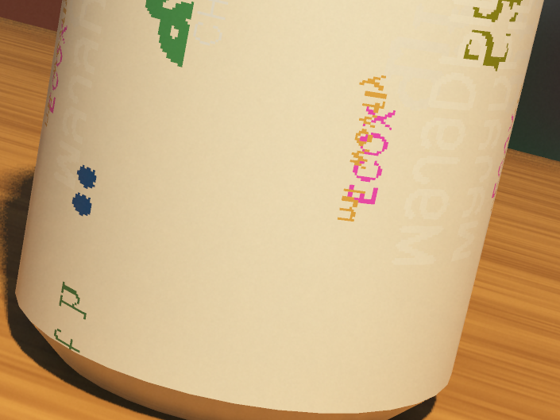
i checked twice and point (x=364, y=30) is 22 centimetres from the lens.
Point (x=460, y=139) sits 24 centimetres from the camera.
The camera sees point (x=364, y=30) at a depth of 22 centimetres.
